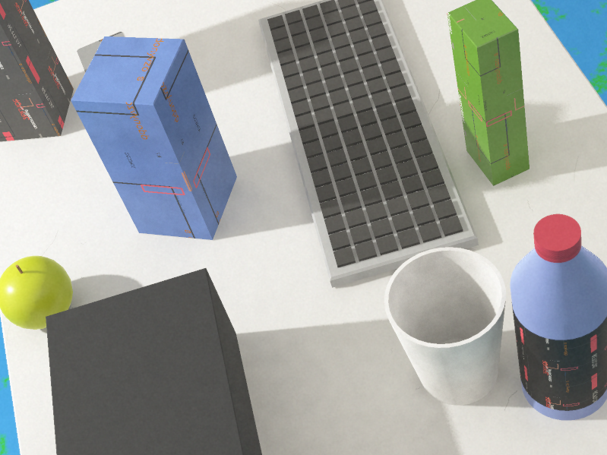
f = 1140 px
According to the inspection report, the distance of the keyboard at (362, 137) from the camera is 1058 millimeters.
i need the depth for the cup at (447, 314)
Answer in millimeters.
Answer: 894
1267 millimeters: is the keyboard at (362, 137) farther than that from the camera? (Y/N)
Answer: N.
